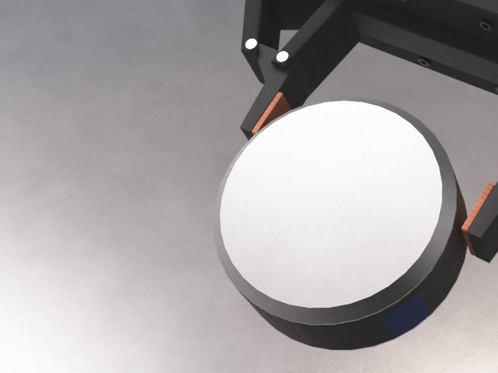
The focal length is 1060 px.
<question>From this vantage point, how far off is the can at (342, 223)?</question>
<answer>0.35 metres</answer>
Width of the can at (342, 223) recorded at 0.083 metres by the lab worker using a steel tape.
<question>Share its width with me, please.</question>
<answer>0.083 metres</answer>
